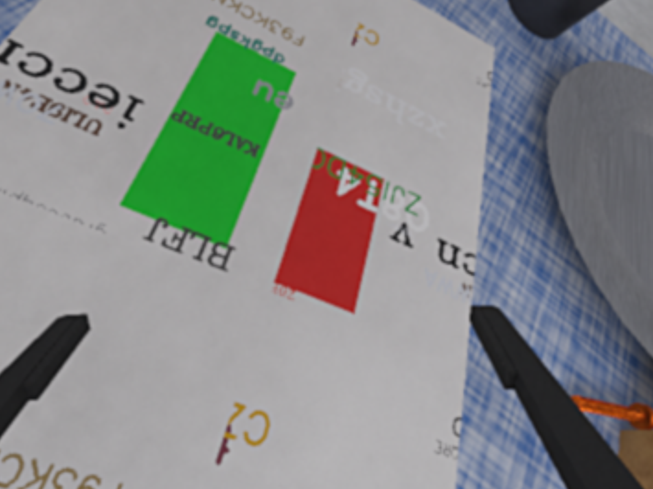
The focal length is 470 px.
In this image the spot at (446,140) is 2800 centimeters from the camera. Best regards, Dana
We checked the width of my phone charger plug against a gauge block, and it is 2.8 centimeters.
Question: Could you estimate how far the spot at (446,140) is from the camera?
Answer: About 24 centimeters, going by the photo. Is 2800 centimeters a typo?

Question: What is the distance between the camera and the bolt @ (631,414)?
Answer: Roughly 21.7 centimeters

